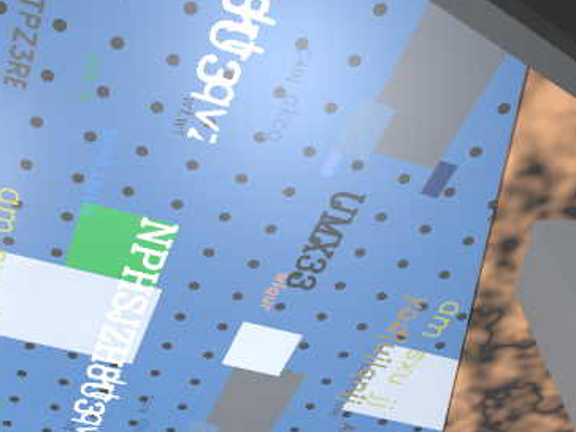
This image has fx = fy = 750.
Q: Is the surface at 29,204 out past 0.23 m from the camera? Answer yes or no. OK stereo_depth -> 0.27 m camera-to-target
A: Yes
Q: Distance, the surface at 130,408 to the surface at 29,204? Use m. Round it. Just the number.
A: 0.12
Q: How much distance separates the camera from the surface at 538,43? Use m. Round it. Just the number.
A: 0.2
